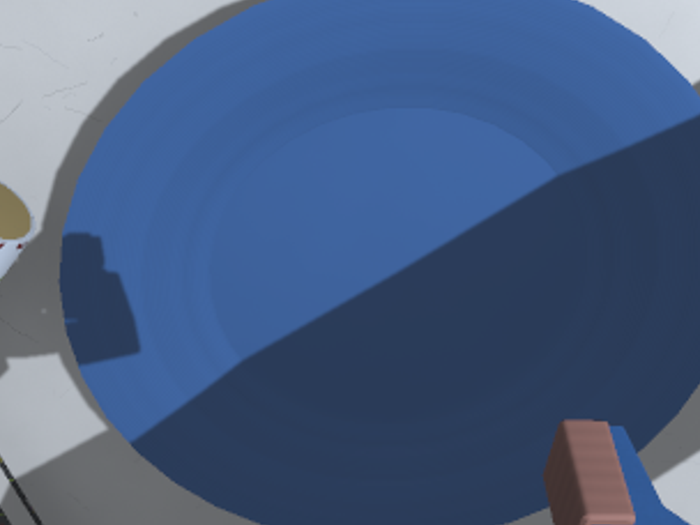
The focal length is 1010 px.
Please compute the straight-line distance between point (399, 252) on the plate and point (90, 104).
11.2 cm
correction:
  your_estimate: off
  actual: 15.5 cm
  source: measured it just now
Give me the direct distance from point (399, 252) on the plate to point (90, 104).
15.5 cm
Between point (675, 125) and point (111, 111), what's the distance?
23.9 cm
